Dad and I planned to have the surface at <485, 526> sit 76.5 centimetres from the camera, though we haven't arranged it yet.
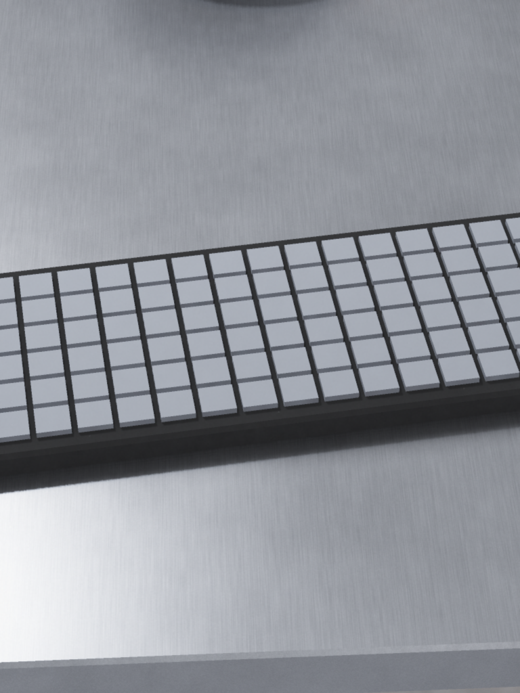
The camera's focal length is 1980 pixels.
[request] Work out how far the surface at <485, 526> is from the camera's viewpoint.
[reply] 87.5 centimetres
